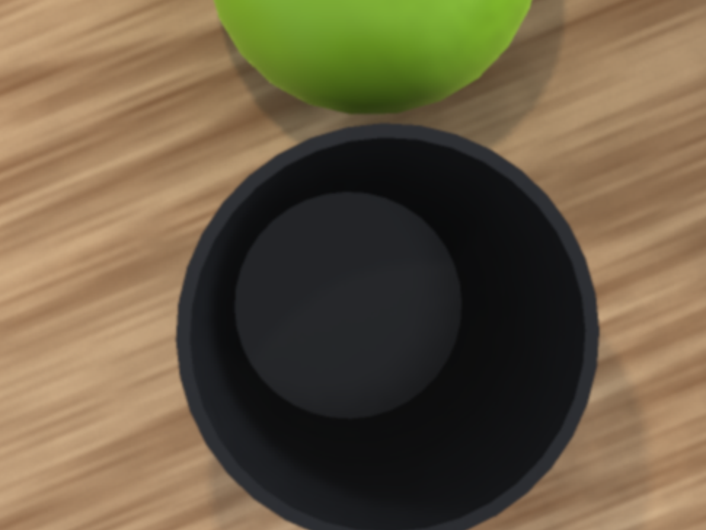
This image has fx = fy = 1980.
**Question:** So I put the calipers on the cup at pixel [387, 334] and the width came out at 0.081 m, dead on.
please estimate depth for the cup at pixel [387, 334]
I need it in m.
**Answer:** 0.451 m

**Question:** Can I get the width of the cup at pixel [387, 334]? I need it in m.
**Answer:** 0.081 m

